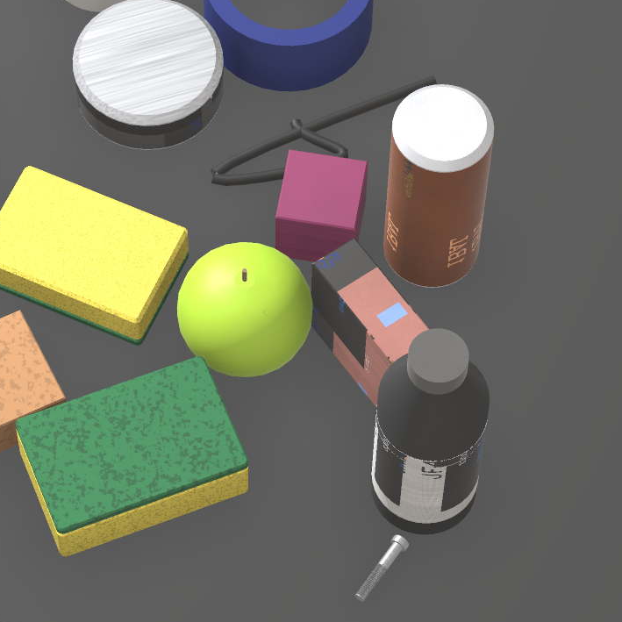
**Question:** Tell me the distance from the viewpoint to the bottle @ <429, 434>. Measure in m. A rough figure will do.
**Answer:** 1.5 meters.

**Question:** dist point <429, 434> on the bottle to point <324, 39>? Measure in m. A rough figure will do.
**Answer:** 0.3 meters.

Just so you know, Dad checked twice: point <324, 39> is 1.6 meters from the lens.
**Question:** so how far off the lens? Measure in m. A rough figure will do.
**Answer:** 1.6 meters.

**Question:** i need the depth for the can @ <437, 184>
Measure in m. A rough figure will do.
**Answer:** 1.5 meters.

